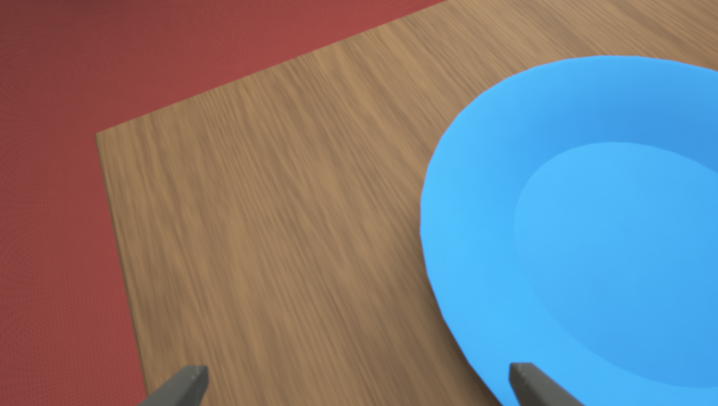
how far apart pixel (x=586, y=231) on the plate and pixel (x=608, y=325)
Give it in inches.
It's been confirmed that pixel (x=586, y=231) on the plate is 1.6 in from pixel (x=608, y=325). 1.6 in
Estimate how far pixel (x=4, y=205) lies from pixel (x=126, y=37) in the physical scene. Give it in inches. 26.8 in
